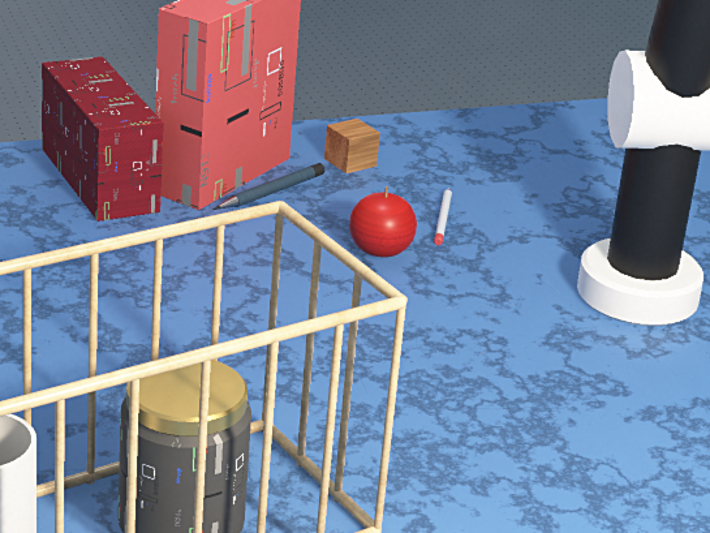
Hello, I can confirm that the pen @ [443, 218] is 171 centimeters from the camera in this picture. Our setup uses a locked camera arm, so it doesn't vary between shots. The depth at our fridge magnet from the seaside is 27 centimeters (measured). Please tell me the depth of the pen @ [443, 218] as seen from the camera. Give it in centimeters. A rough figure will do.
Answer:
171 centimeters
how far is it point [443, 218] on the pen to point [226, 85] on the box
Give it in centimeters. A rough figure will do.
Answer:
24 centimeters
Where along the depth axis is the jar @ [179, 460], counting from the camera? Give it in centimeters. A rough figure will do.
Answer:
119 centimeters
